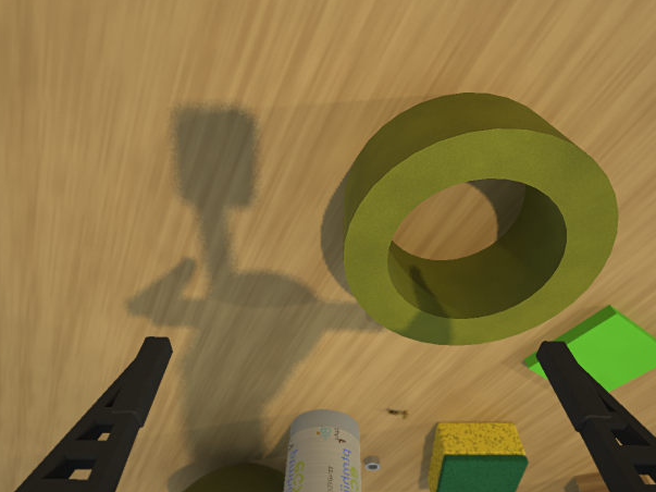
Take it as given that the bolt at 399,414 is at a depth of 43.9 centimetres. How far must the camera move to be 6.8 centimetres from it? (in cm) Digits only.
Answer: 37.1
